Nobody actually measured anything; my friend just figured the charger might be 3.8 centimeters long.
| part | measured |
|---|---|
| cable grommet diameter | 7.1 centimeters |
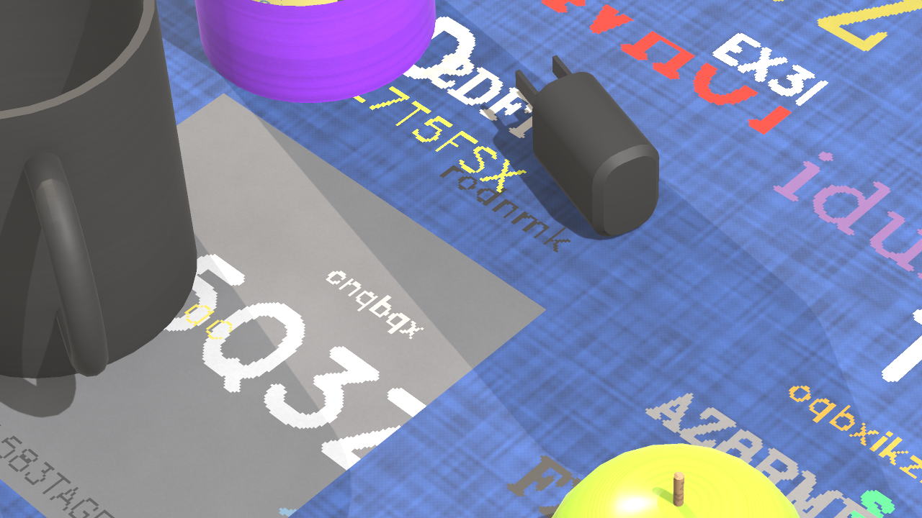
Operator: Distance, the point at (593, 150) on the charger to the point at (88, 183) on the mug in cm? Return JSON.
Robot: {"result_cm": 14.8}
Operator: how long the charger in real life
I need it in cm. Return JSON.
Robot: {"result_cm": 4.9}
